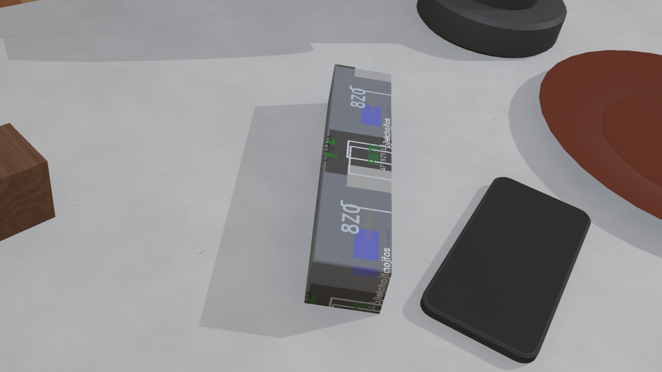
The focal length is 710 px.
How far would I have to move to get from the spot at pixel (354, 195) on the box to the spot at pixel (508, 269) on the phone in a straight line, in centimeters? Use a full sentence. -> In the real scene, the spot at pixel (354, 195) on the box and the spot at pixel (508, 269) on the phone are separated by 10.5cm, point to point.
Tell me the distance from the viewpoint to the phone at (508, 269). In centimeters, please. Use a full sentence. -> The range from the camera to the phone at (508, 269) is 43.2cm.
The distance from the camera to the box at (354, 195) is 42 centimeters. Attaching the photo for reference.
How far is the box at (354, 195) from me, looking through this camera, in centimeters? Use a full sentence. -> The camera sees the box at (354, 195) at a depth of 42cm.
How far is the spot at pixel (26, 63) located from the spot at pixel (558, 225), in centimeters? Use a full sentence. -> From the spot at pixel (26, 63) to the spot at pixel (558, 225) it is 40.2cm.
